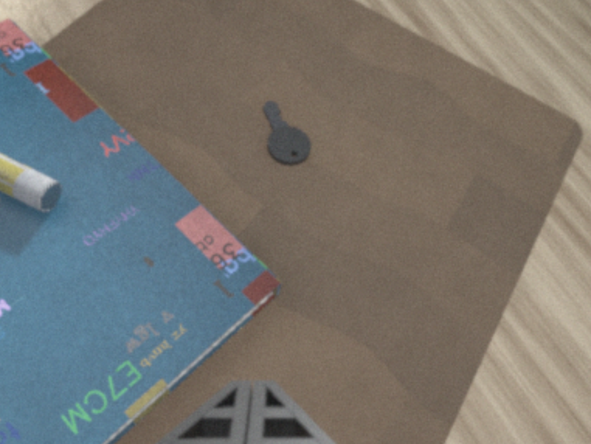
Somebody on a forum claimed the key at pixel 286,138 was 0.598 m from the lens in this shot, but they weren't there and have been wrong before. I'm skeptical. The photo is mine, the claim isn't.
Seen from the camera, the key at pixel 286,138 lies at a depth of 0.292 m.
